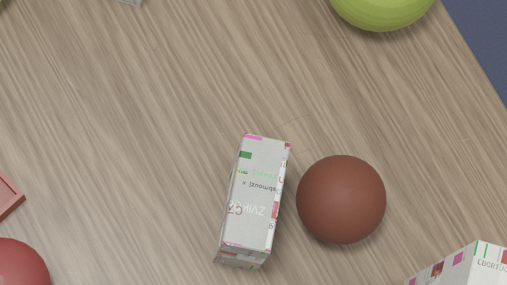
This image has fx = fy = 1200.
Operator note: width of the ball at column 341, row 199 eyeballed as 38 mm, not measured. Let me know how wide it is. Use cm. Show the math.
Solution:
Distance from the camera ≈ 74.3 cm
Opposite edges: (296, 199), (386, 199)
Span in the image = 386 - 296 = 90 px
True span = distance from the camera * span in the image / focal length = 74.3 * 90 / 1200 = 5.6 cm
